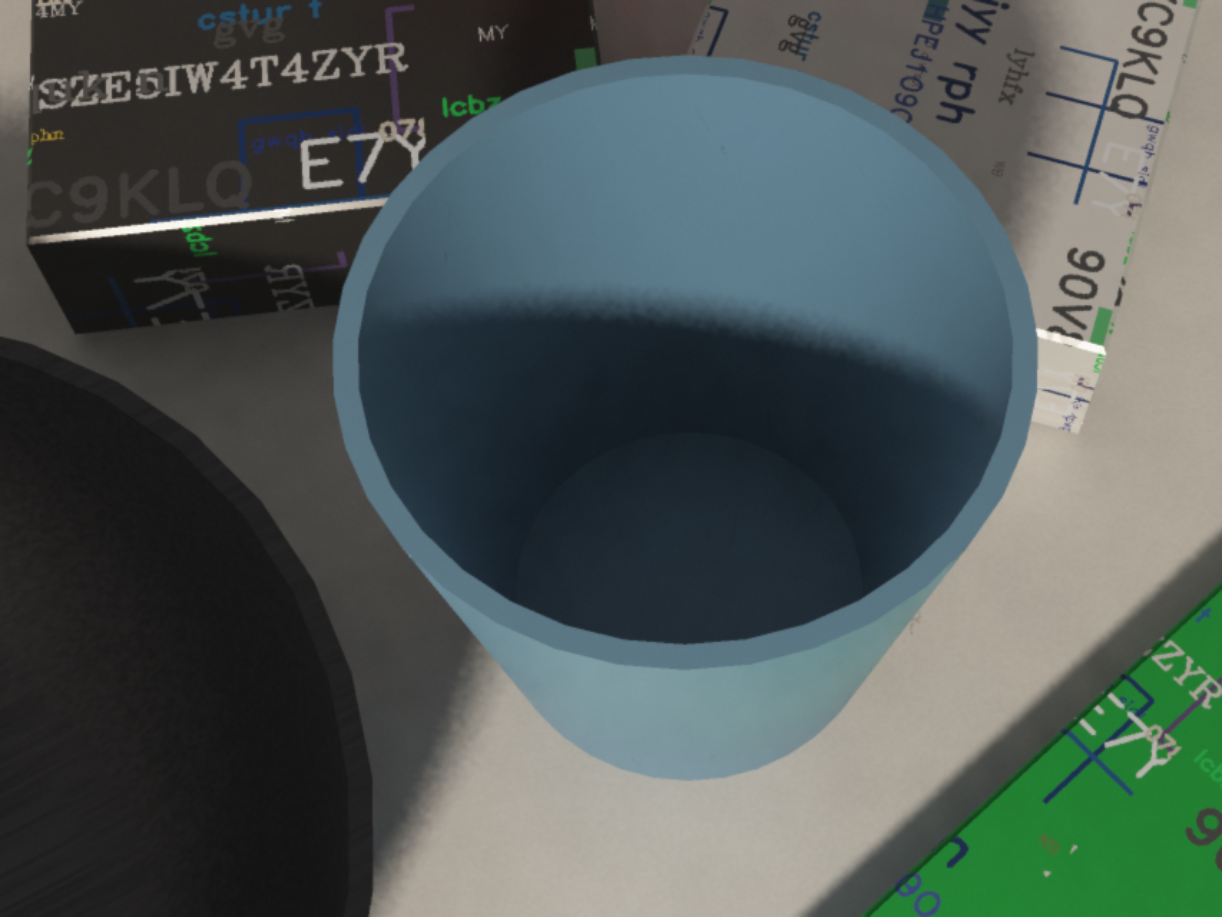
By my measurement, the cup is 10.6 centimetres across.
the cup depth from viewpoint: 39.8 centimetres
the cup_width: 10.6 centimetres
